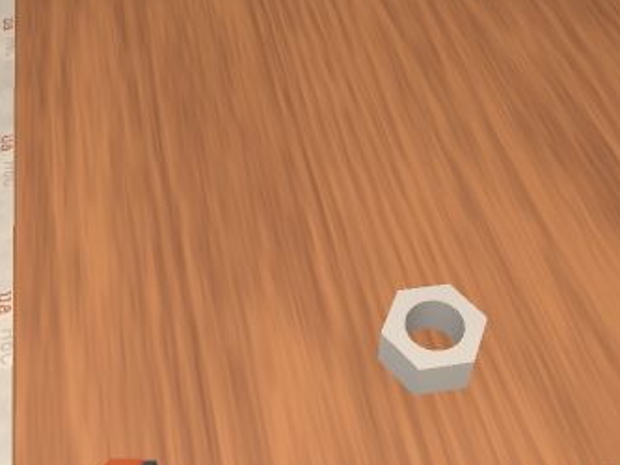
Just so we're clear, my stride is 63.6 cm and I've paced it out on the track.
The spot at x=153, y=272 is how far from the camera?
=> 36.5 cm.
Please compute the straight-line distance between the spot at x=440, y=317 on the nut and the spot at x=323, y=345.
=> 5.1 cm.
